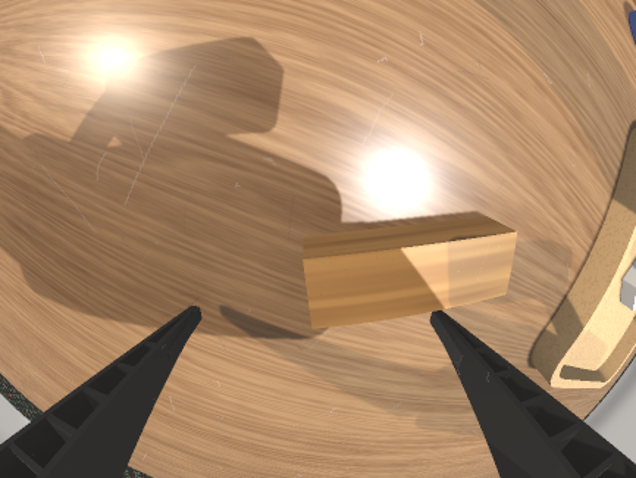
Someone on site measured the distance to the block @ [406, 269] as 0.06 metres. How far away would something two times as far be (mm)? That comes to 120mm.
